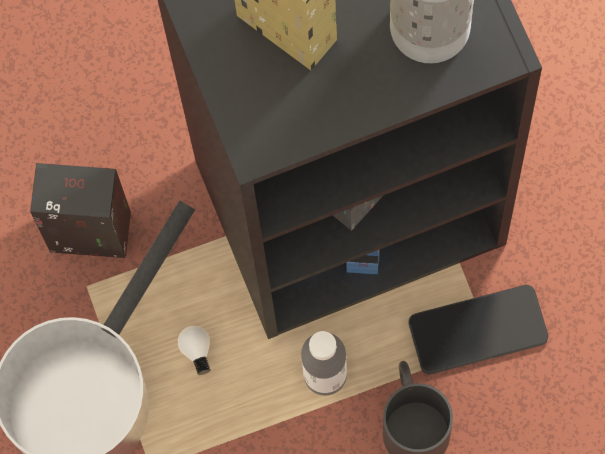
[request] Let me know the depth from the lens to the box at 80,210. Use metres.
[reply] 2.56
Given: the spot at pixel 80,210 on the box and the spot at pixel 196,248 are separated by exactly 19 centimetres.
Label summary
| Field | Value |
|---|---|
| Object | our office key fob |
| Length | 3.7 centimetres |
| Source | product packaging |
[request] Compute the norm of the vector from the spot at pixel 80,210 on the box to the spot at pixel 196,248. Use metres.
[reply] 0.19
